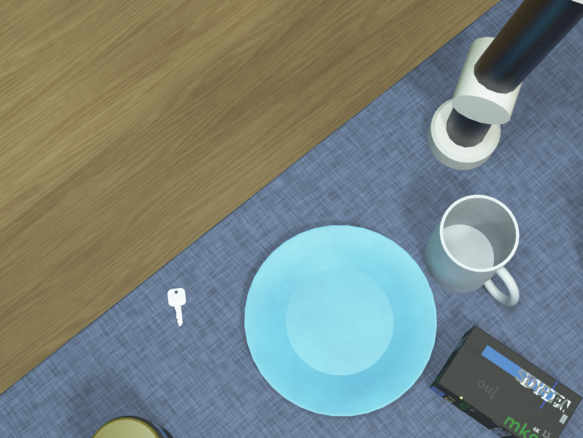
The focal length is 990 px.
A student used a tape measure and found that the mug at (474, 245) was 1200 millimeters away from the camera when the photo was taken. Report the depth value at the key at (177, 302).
Roughly 1181 millimeters
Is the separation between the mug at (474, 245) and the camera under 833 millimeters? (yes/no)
No
